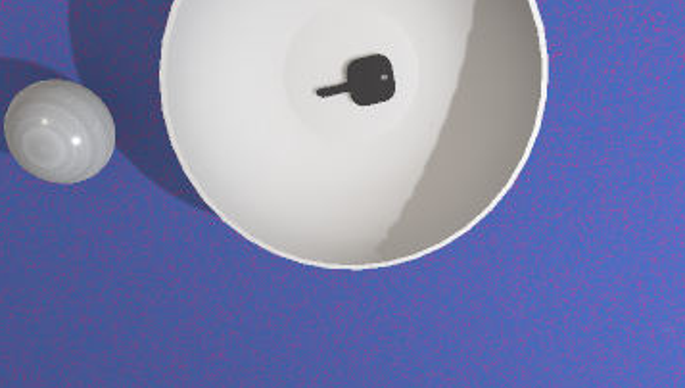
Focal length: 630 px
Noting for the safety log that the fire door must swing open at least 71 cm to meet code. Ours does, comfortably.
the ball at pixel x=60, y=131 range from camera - 33.7 cm
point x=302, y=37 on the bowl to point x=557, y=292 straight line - 25 cm
